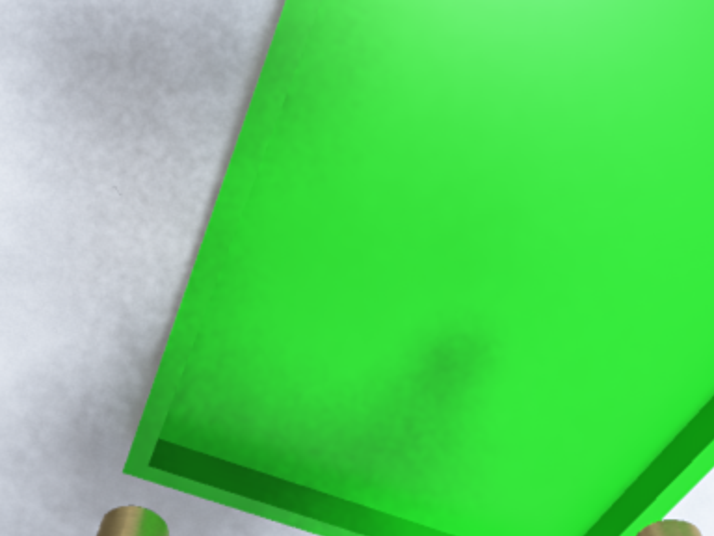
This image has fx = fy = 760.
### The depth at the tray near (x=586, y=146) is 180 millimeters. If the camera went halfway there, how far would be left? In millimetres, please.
90

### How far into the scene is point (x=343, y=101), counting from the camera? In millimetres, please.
177

